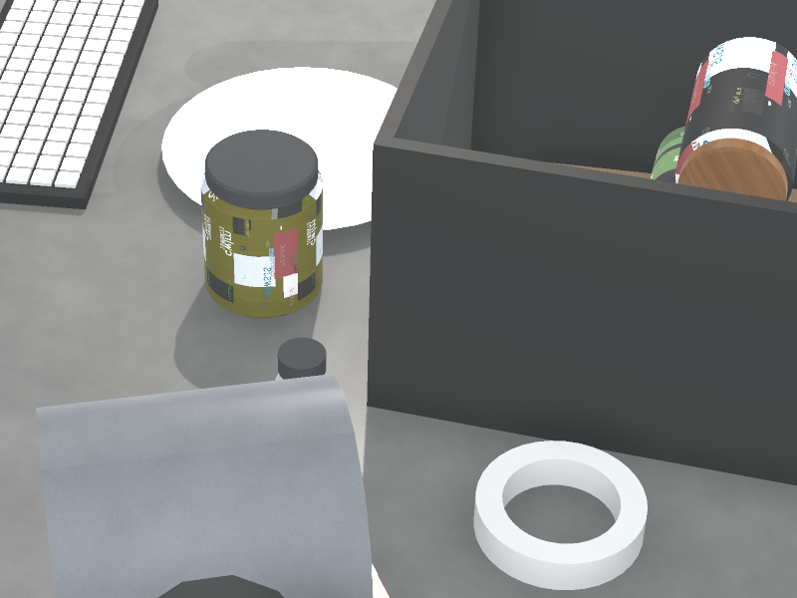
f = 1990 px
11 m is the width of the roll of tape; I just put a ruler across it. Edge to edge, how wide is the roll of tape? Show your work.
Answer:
11 m can't be right, so I'll go by the picture.
Depth ≈ 126.0 cm
Edges: (475, 503), (643, 527)
Span in the image = √((643 − 475)² + (527 − 503)²) = 170 px
Real span = depth × span in the image ÷ focal length = 126.0 × 170 ÷ 1990 = 10.8 cm
